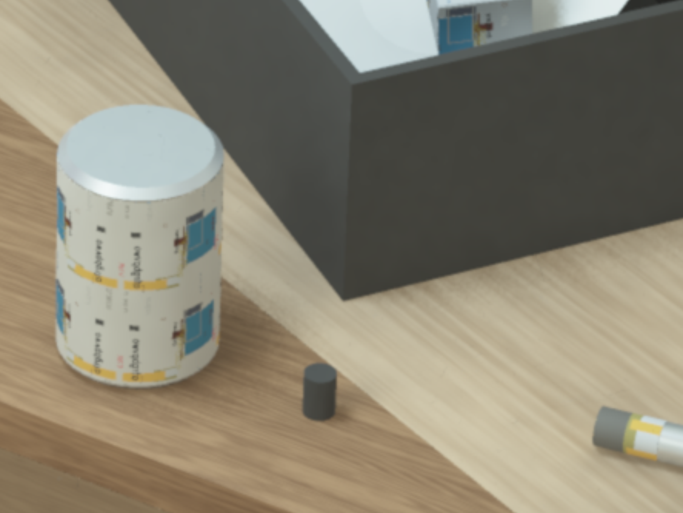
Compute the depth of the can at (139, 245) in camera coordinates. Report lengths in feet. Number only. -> 8.2
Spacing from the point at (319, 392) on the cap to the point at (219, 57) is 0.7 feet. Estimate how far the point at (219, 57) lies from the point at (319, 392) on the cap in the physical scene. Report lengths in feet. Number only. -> 0.7
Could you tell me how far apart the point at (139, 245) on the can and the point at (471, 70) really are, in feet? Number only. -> 0.6
